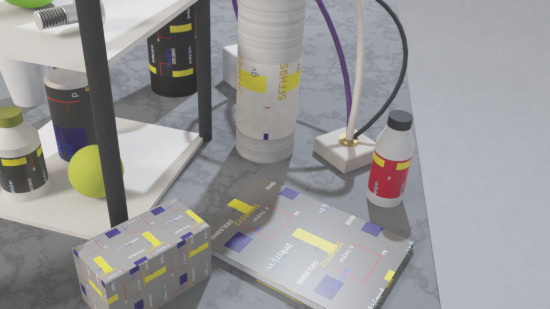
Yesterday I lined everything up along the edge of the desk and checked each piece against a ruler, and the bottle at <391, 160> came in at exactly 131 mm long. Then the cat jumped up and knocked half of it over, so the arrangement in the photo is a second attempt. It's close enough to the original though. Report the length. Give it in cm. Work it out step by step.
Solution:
True size = 13.1 cm, as given
Answer: 13.1 cm
